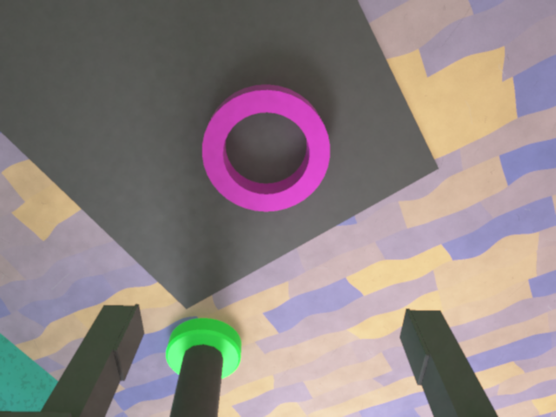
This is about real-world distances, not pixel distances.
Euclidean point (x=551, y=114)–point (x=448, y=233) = 14 cm.
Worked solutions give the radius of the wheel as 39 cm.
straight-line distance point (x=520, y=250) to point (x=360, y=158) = 22 cm.
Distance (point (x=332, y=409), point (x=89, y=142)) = 47 cm.
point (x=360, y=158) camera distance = 36 cm.
